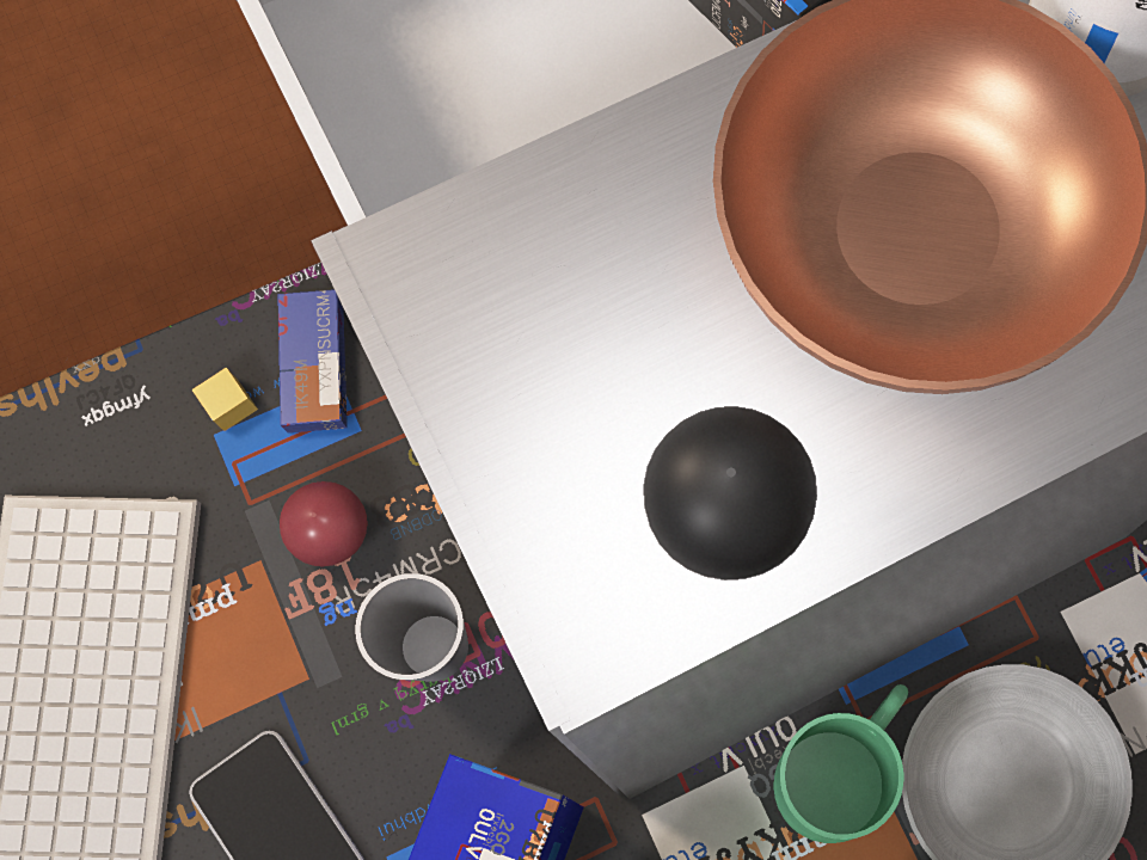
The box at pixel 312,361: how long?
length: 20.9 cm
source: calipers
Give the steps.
Physical size: about 20.9 cm (as stated)
There's nothing to calculate: the length is 20.9 cm.
